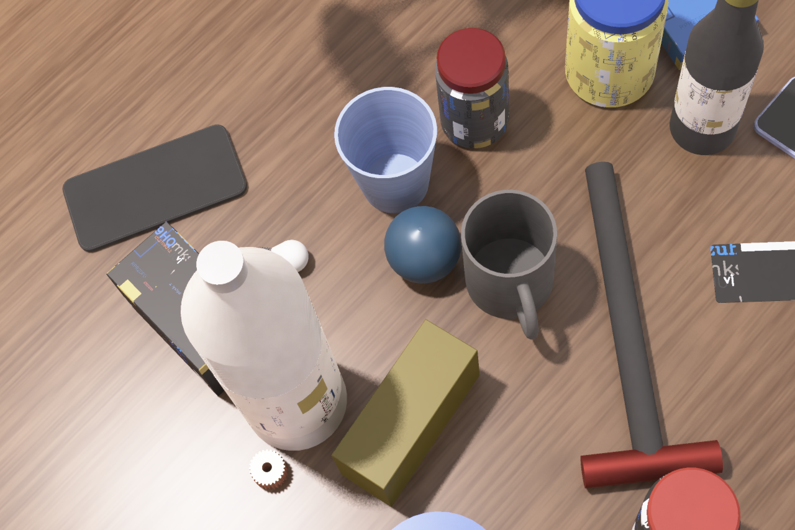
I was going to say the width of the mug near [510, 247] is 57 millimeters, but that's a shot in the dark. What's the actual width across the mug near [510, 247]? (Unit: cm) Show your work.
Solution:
Distance ~ 105.3 cm
Opposite edges: (463, 260), (554, 267)
Size in the image = sqrt((554 - 463)**2 + (267 - 260)**2) = 91 px
Focal length ~ 1300 px
Actual size = distance * size in the image / focal length = 105.3 * 91 / 1300 = 7.4 cm
